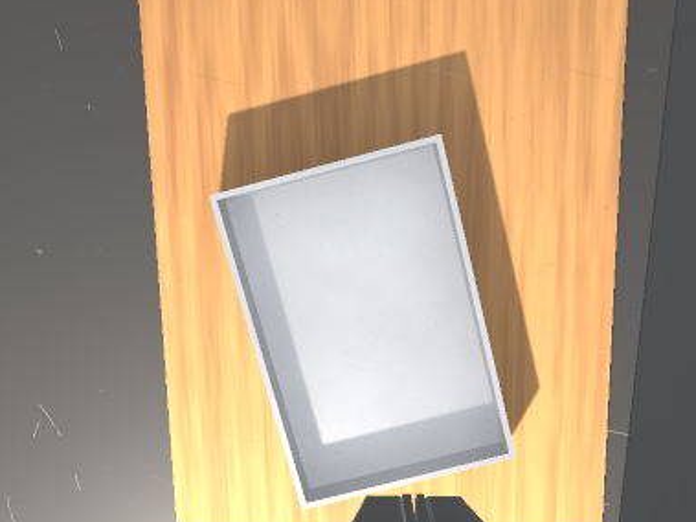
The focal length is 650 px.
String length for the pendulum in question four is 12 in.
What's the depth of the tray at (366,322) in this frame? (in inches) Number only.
13.8
